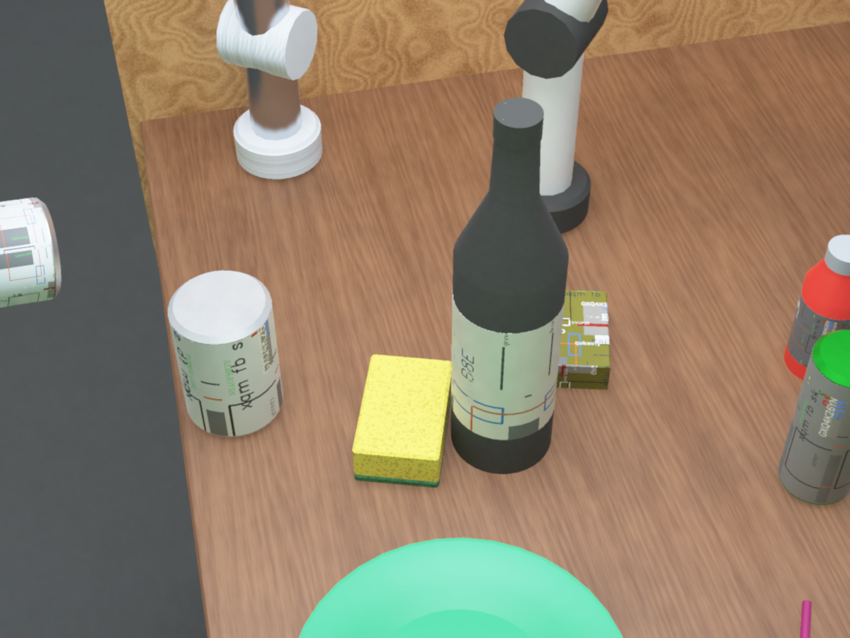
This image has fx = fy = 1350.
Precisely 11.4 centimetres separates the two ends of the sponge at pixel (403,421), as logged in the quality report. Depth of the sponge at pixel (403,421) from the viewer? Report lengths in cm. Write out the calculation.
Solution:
Actual span ≈ 11.4 cm (as stated)
Edge pixels: (393, 484), (411, 358)
Span in the image = √((411 − 393)² + (484 − 358)²) = 127 px
Depth = focal length × actual span ÷ span in the image = 1350 × 11.4 ÷ 127 = 121.2 cm
